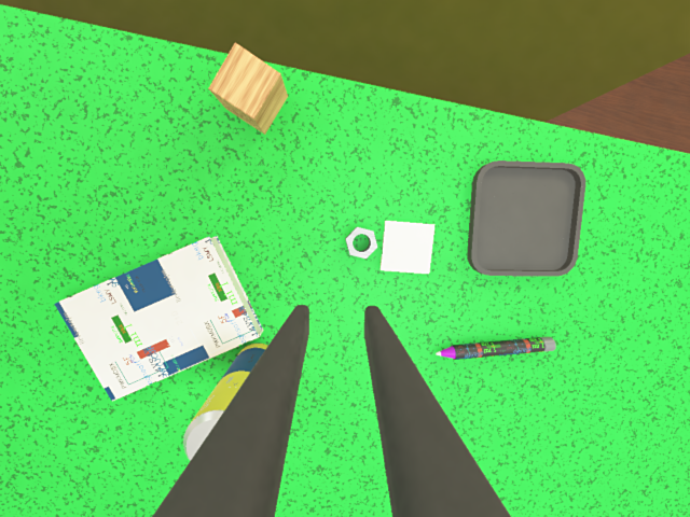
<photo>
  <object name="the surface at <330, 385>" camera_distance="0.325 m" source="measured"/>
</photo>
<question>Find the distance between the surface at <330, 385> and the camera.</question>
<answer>Along the camera's viewing axis, the surface at <330, 385> is 0.325 m out.</answer>
